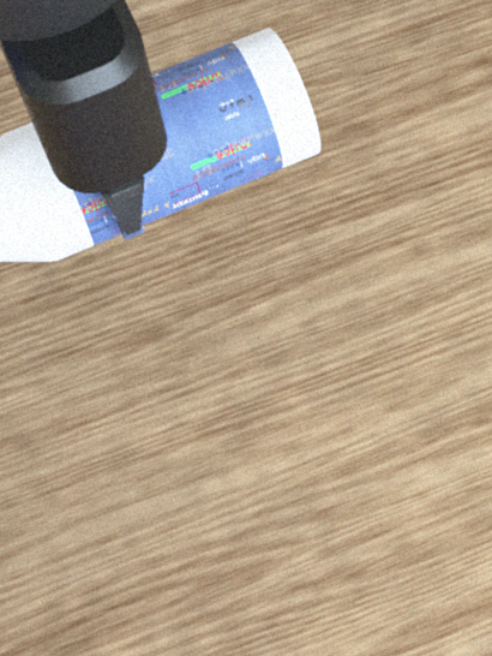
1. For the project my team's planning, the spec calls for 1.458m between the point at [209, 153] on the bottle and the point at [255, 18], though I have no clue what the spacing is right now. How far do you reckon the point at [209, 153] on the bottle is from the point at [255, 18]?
1.136m
